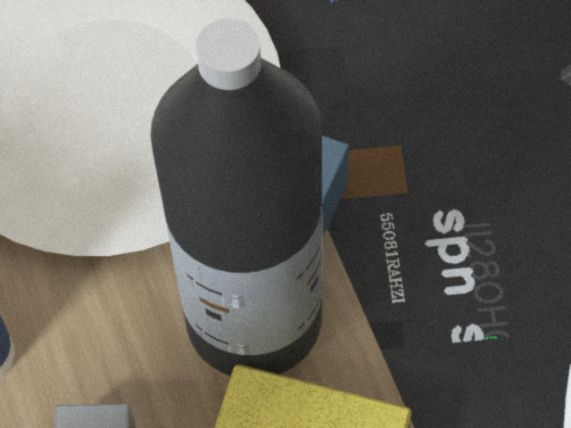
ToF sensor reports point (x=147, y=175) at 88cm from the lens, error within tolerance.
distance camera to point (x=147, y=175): 88cm
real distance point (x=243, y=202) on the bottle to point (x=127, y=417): 17cm
